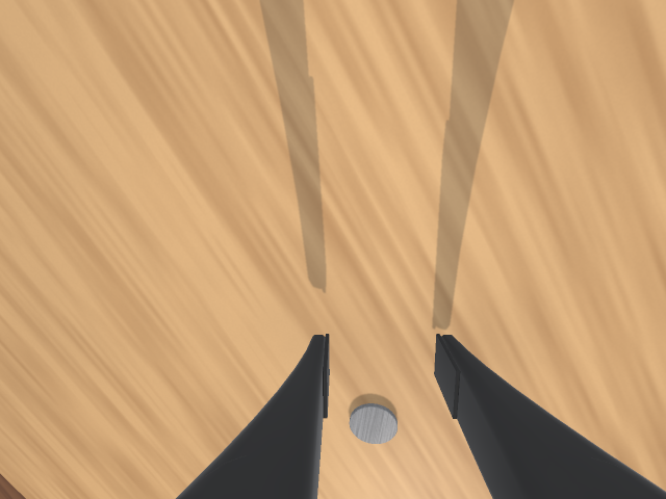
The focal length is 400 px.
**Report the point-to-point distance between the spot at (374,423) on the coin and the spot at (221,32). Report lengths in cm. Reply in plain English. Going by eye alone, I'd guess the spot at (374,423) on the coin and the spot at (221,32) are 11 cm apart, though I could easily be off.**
Measured point to point, the spot at (374,423) on the coin and the spot at (221,32) are 14 cm apart.

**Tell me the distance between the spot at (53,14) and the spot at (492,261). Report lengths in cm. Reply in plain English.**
The vector from the spot at (53,14) to the spot at (492,261) has a length of 15 cm.

